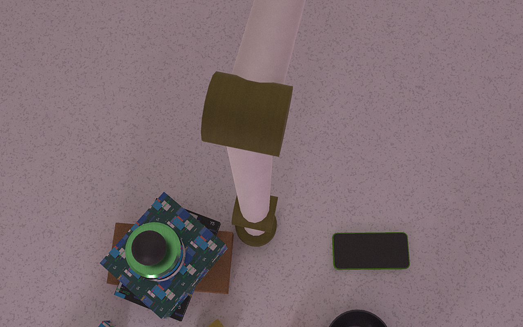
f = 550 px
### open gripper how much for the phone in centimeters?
About 6.8 cm

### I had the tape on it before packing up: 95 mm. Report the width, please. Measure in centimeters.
9.5 cm

